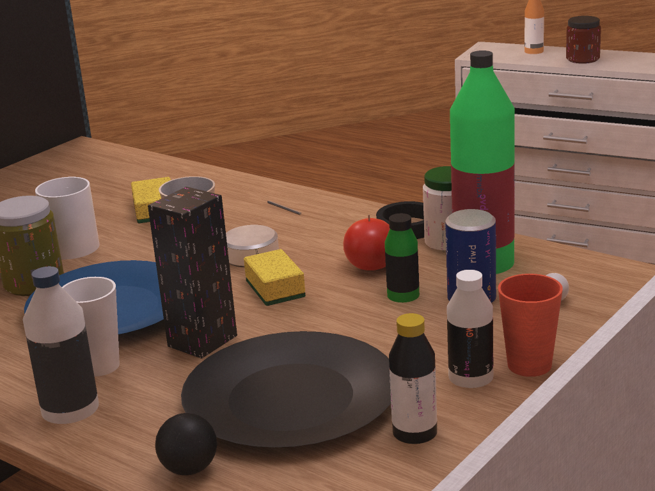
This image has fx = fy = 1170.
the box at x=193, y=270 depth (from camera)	1.46 meters
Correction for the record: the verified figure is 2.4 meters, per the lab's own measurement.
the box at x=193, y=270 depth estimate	2.4 meters
